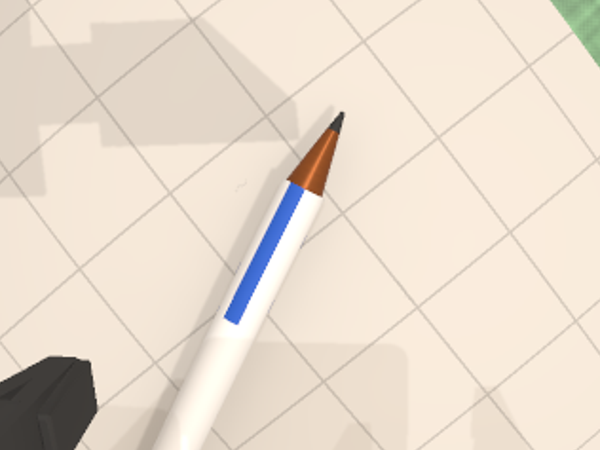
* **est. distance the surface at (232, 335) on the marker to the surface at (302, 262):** 30 millimetres
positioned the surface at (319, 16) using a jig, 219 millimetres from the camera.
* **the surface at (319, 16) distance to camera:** 219 millimetres
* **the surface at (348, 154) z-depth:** 222 millimetres
